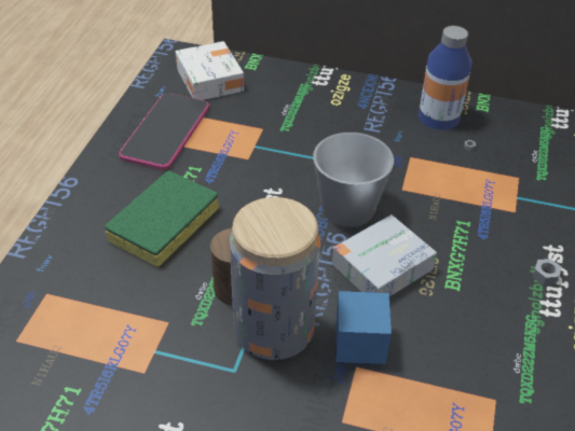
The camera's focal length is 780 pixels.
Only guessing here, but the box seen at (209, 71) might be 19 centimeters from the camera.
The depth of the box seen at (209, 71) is 106.3 centimeters.
